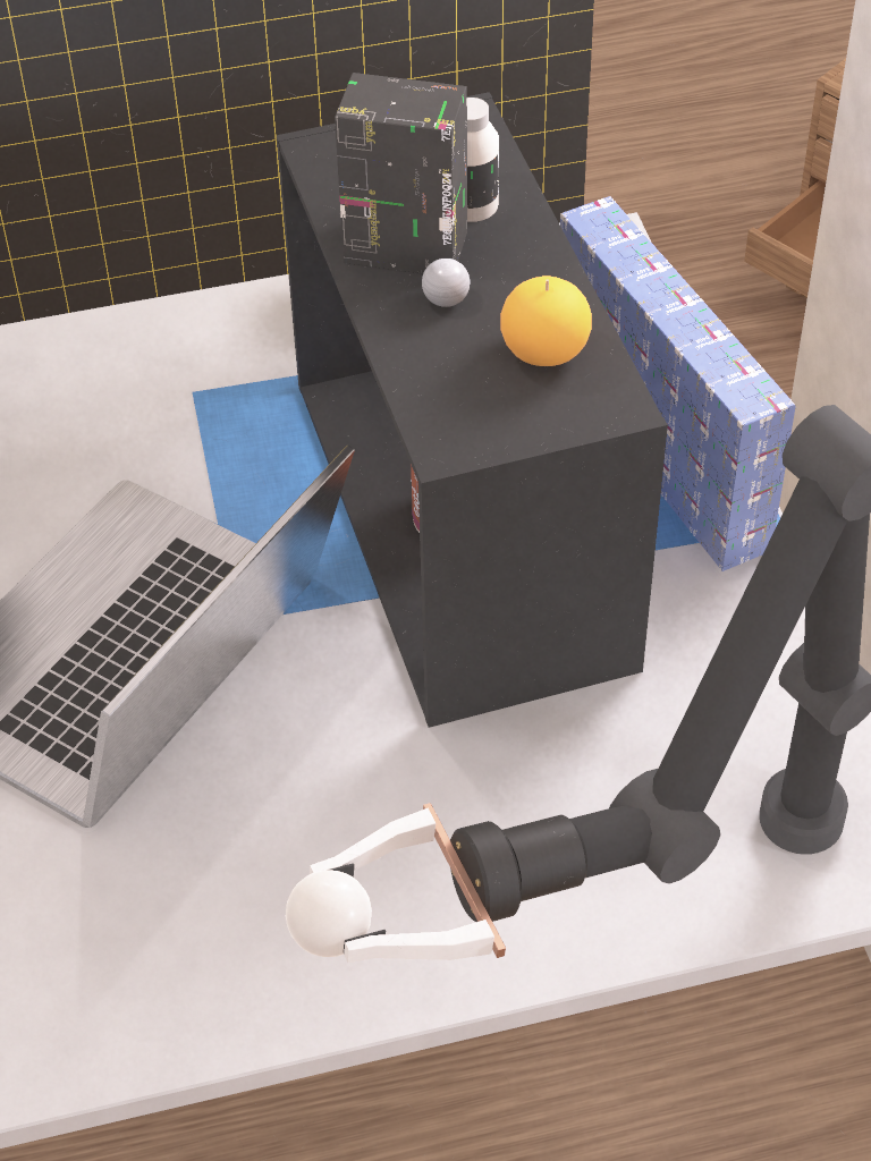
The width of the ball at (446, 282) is 4 centimeters.
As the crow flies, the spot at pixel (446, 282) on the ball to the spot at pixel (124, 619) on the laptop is 46 centimeters.
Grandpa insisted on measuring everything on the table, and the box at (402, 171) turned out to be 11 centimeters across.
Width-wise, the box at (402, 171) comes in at 11 centimeters.
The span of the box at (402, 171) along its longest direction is 17 centimeters.
